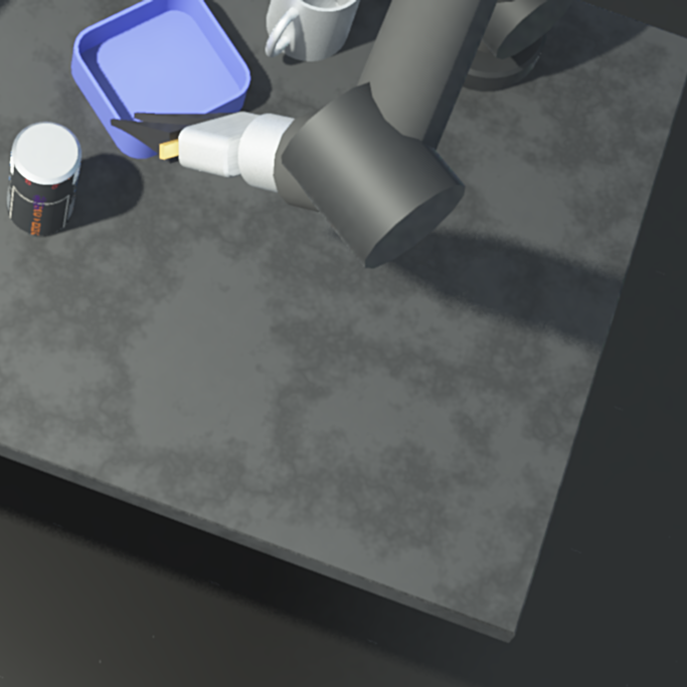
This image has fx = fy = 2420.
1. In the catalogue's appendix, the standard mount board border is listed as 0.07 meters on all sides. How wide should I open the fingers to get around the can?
Approx. 0.06 meters.
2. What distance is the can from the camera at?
Approx. 2.28 meters.
